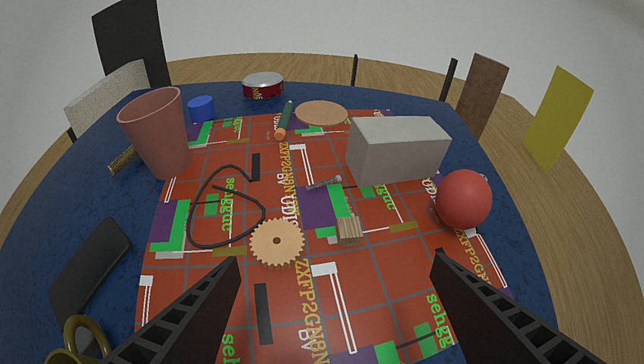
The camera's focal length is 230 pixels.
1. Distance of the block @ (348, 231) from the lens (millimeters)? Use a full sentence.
The distance from the camera to the block @ (348, 231) is 207 millimeters.
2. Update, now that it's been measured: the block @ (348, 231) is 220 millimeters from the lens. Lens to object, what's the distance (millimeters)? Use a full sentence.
The scene depth at the block @ (348, 231) is 220 millimeters.
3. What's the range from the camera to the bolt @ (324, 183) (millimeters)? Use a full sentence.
The camera sees the bolt @ (324, 183) at a depth of 279 millimeters.
